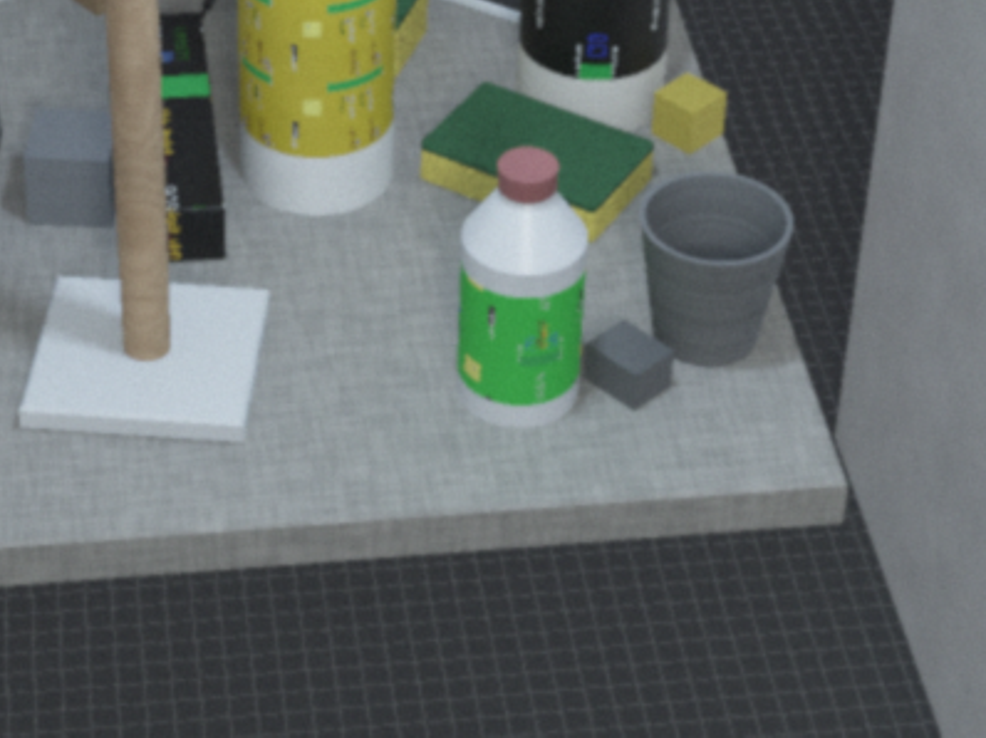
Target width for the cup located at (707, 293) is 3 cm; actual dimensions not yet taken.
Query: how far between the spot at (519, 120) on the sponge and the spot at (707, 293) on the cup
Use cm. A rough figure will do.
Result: 22 cm
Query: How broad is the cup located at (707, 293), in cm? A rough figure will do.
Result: 7 cm
